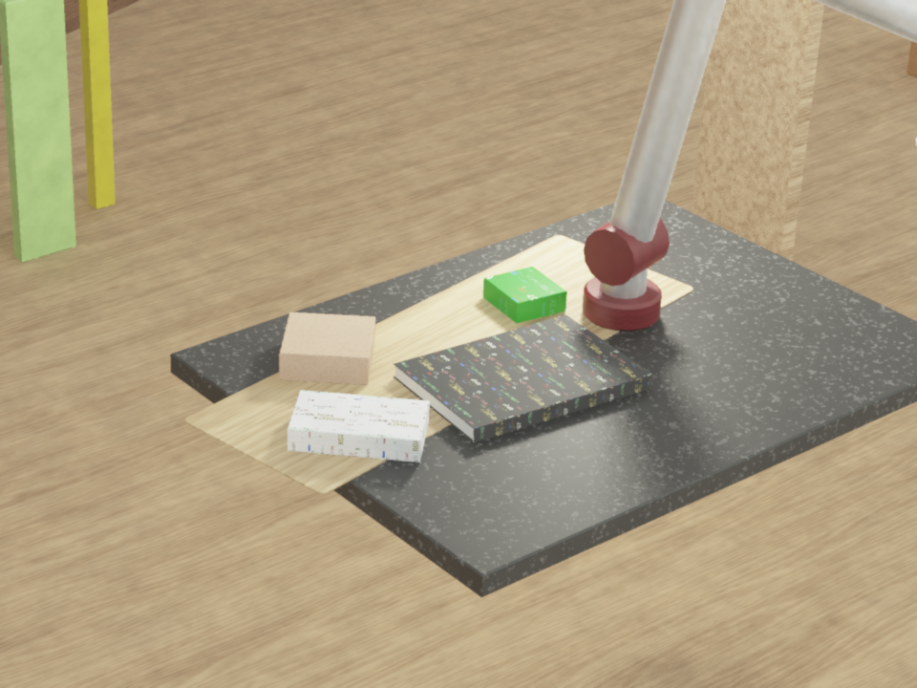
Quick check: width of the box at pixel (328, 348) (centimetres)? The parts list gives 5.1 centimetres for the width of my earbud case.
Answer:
Around 10 centimetres
